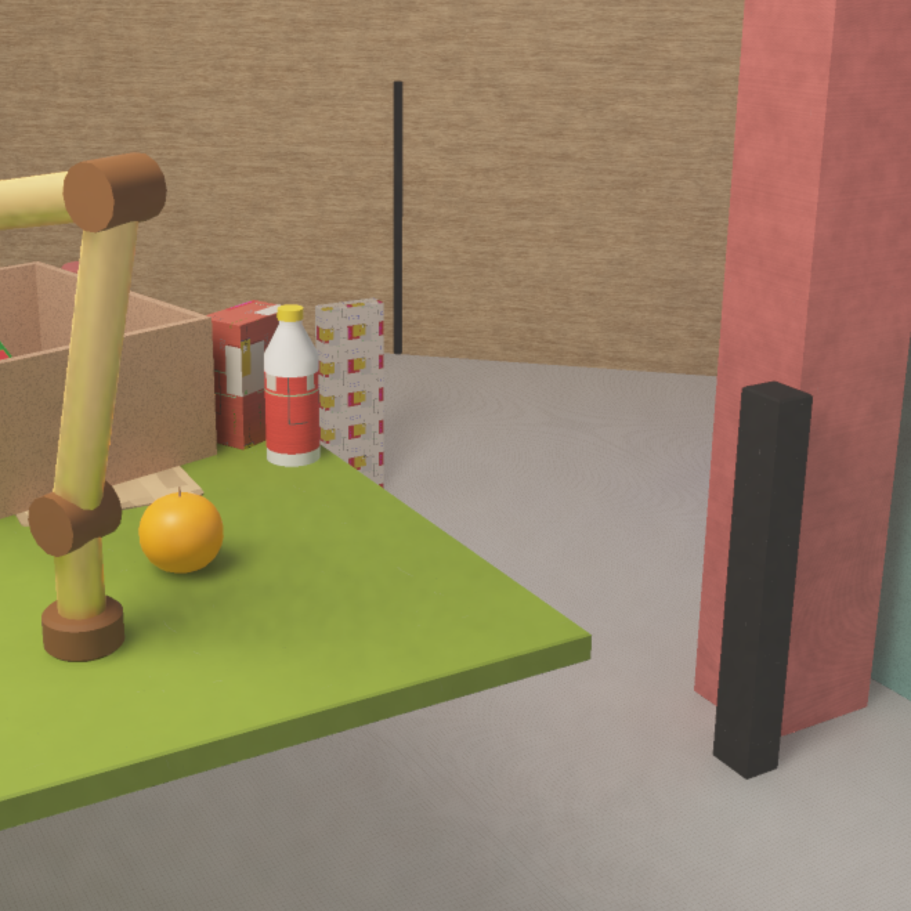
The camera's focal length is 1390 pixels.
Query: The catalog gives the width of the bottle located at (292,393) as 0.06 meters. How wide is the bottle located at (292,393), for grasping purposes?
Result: No need to estimate: it's 0.06 meters.
